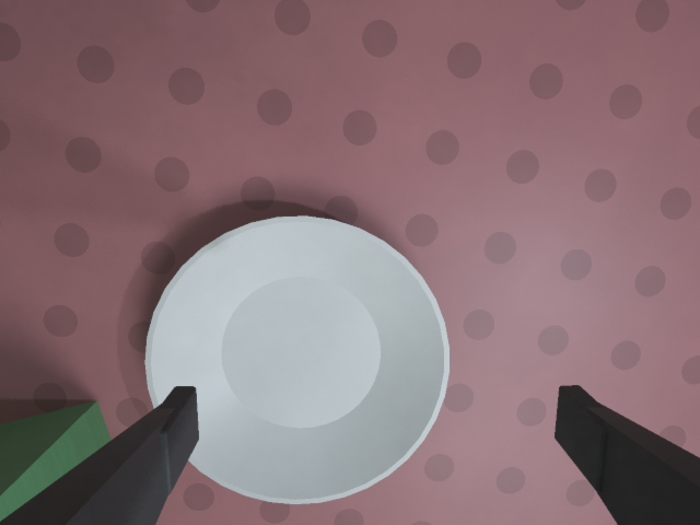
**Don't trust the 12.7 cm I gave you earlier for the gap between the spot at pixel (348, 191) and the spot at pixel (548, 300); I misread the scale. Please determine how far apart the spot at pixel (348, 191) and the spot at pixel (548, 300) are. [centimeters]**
13.5 cm

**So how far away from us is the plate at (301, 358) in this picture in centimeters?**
28.5 cm

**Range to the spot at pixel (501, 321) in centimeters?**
29.2 cm

